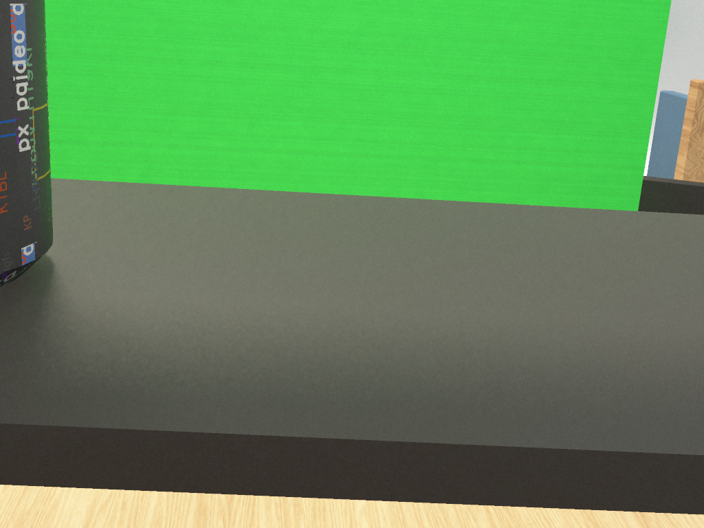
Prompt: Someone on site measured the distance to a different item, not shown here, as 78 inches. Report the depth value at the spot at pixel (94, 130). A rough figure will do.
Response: 34 inches

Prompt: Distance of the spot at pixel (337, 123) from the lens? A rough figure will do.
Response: 35 inches

